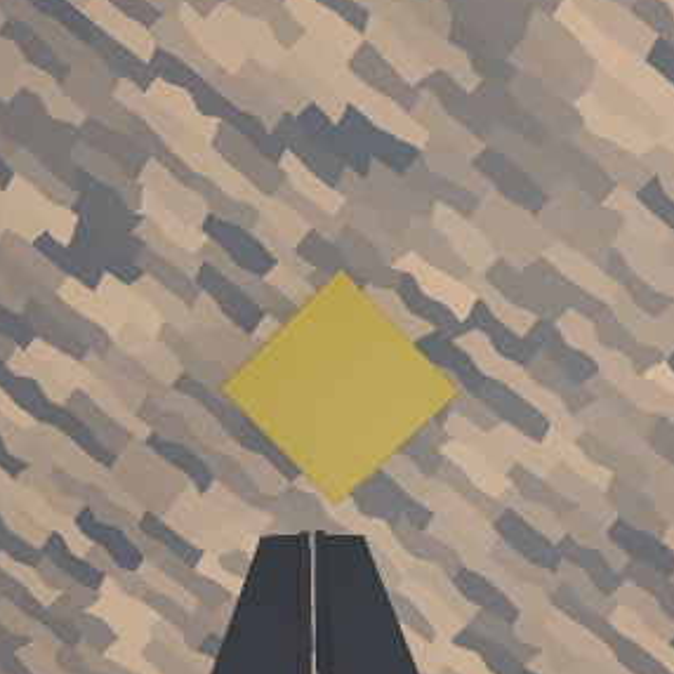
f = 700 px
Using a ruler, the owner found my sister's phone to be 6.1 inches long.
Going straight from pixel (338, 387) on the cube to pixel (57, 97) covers 6.9 inches.
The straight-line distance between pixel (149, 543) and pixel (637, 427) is 8.5 inches.
